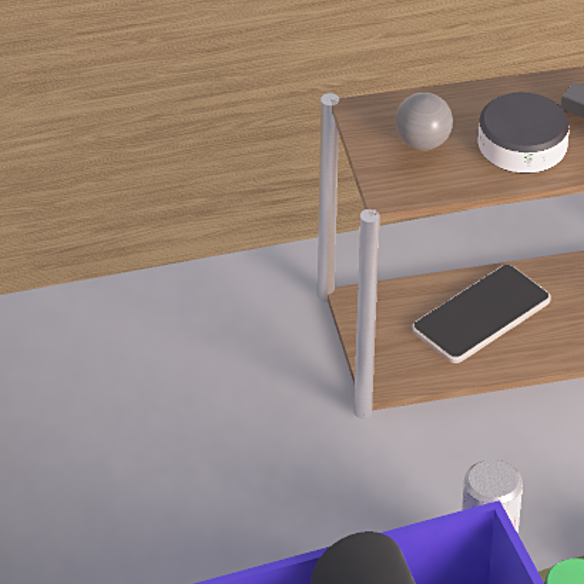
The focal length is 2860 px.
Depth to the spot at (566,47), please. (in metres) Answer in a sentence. The depth is 4.28 meters.
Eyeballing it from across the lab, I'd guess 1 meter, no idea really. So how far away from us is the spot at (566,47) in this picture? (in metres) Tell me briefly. 4.28 meters from the camera.
